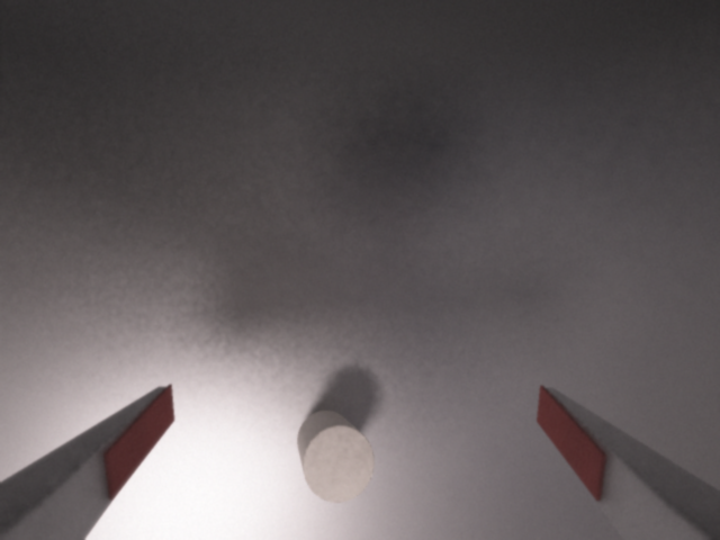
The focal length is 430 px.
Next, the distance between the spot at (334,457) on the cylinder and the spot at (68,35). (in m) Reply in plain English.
They're about 0.27 meters apart.

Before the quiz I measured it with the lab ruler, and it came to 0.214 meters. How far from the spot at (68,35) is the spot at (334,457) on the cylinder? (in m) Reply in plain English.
It's 0.214 meters, as stated.

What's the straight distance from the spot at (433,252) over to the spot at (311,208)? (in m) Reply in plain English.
It comes to 0.061 meters.

